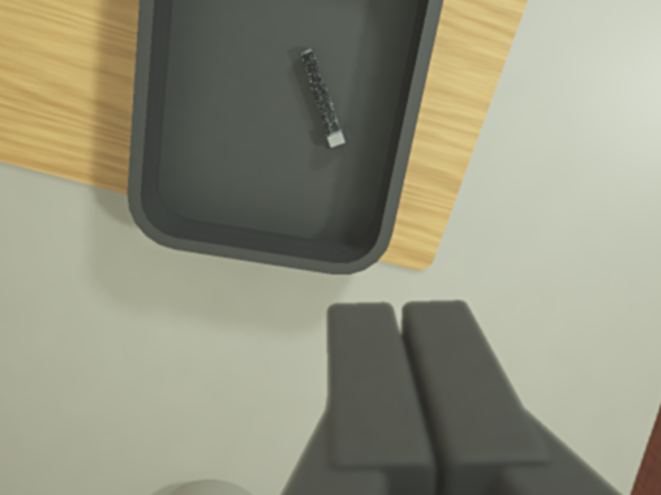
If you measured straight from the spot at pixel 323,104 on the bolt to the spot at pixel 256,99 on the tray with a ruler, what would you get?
~4.4 centimeters
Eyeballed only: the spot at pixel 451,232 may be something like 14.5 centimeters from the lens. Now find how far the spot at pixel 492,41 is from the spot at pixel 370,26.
~7.5 centimeters
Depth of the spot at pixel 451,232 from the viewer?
~40 centimeters
